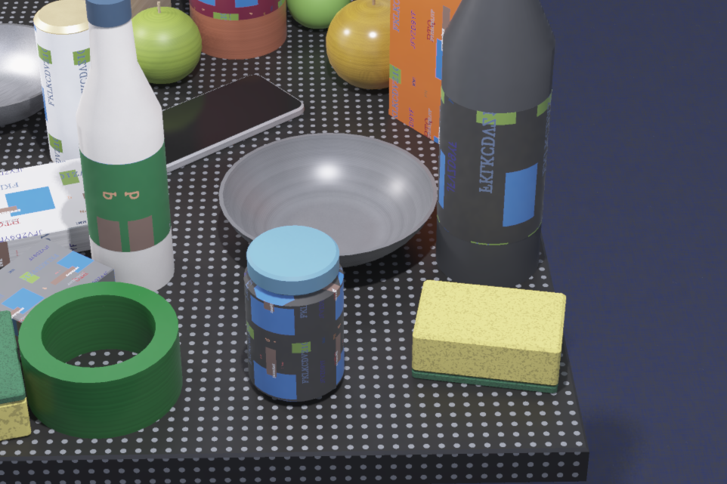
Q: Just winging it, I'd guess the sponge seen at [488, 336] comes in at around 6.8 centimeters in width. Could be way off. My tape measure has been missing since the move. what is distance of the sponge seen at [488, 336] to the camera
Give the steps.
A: Real size ≈ 9.7 cm
Opposite edges: (414, 328), (560, 343)
Size in the image = √((560 − 414)² + (343 − 328)²) = 147 px
Focal length ≈ 1640 px
Depth = focal length × real size ÷ size in the image = 1640 × 9.7 ÷ 147 = 108.2 cm
